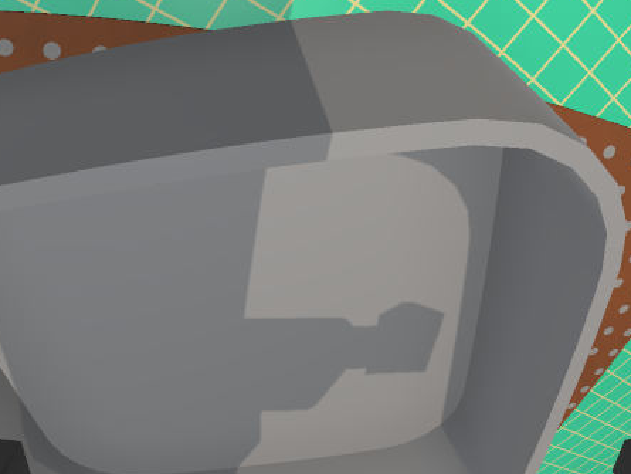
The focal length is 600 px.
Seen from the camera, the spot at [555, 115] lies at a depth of 117mm.
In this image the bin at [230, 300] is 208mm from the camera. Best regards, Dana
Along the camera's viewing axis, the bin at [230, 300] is 208mm out.
